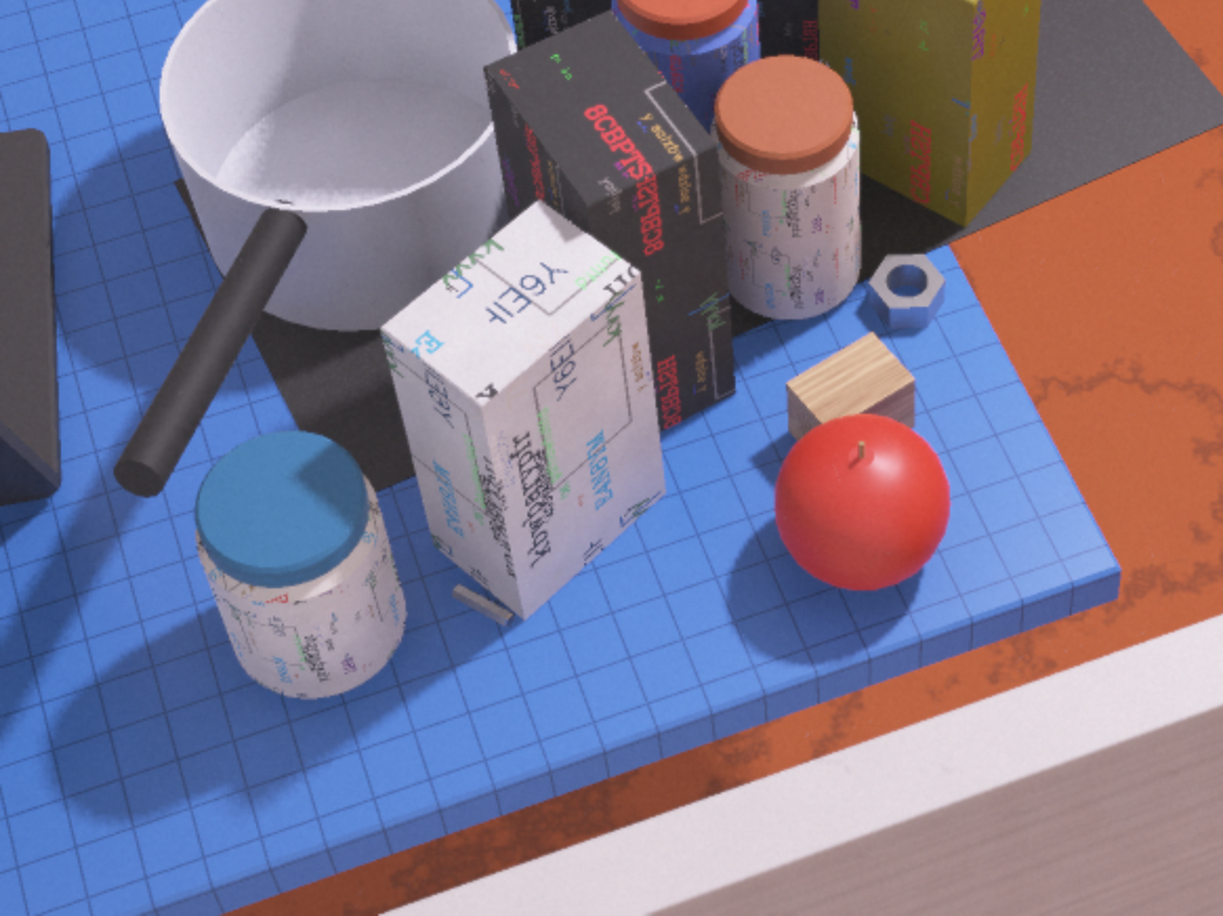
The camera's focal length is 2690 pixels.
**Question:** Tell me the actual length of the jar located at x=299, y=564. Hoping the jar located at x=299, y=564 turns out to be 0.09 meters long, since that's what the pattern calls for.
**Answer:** 0.12 meters.

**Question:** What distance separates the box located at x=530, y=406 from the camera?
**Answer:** 1.11 meters.

